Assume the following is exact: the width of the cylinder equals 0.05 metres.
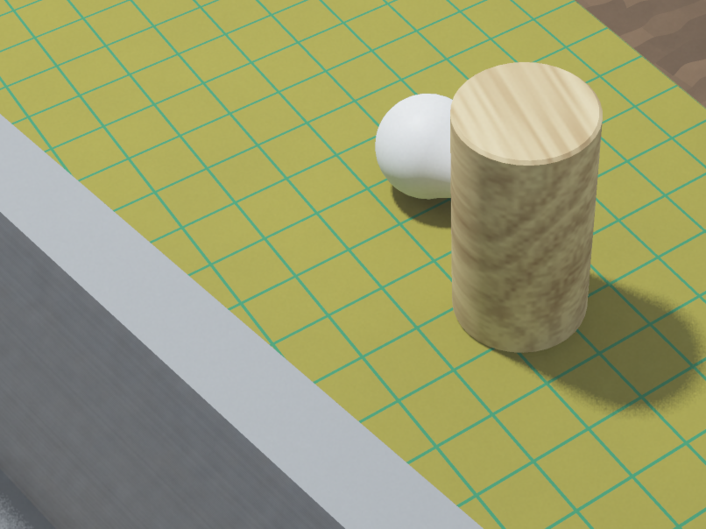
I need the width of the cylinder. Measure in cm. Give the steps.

Physical size ≈ 5.0 cm (given)
Answer: 5.0 cm
